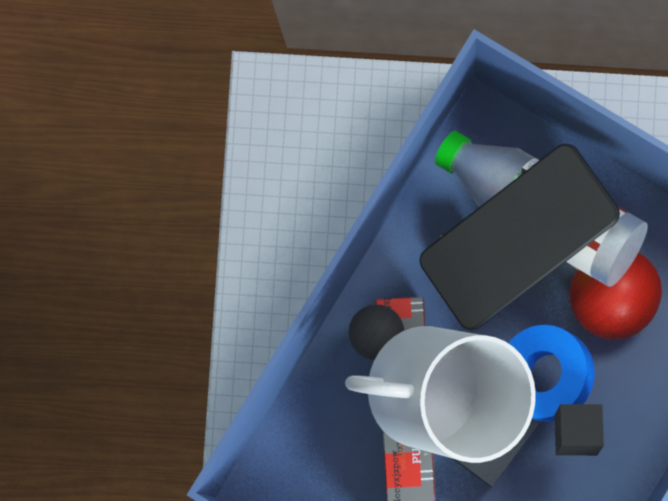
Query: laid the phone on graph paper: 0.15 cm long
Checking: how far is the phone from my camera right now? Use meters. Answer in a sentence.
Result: It's roughly 2.04 meters from the lens.
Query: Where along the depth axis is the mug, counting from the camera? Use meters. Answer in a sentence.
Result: The depth is 2.05 meters.
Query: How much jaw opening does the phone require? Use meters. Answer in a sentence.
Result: My estimate is 0.07 meters.
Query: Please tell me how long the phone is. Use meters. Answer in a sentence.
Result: Roughly 0.15 meters. The 0.15 cm figure must have the wrong number or unit.
